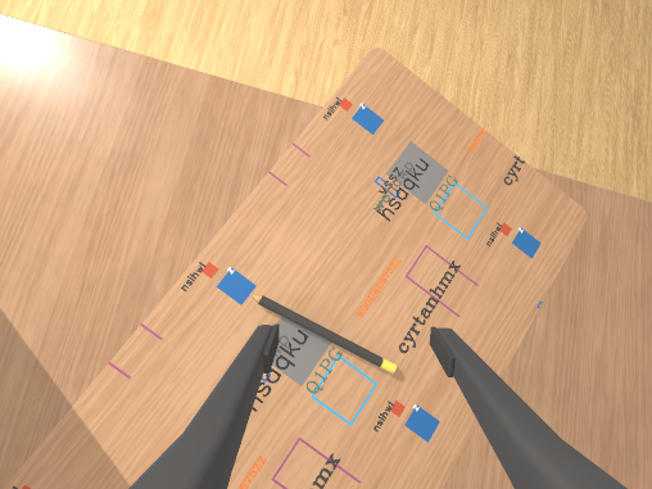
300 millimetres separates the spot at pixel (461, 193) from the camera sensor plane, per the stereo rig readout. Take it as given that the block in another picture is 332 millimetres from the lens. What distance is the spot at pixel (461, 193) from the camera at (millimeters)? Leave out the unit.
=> 300
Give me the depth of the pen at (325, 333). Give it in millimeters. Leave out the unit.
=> 255
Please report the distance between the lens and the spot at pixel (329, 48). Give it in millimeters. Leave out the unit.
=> 1062
